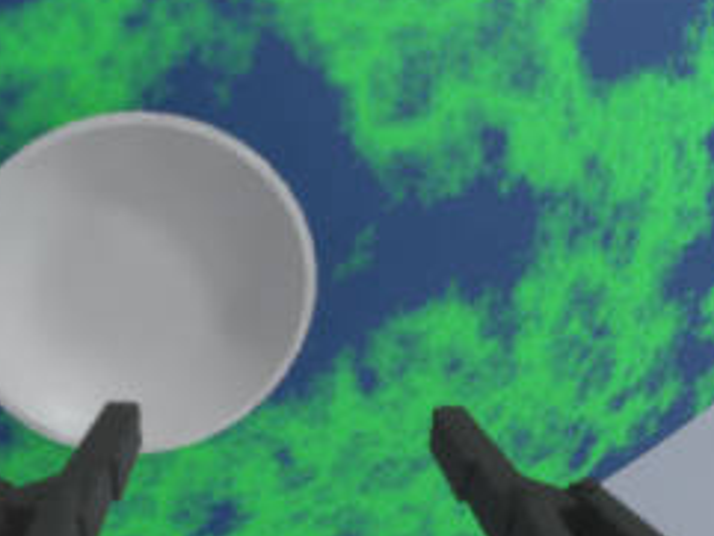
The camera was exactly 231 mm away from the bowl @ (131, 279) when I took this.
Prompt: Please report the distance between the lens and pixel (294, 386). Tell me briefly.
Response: The camera is separated from pixel (294, 386) by 290 mm.

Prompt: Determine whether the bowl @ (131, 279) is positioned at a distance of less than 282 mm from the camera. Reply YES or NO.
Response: YES

